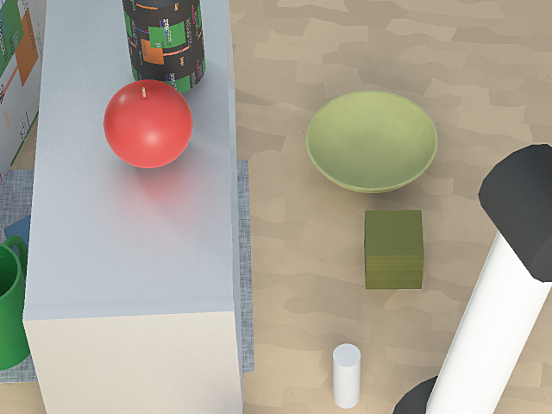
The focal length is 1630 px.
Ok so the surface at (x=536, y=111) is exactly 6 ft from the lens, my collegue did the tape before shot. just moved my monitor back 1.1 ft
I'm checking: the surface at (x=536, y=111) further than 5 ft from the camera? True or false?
True
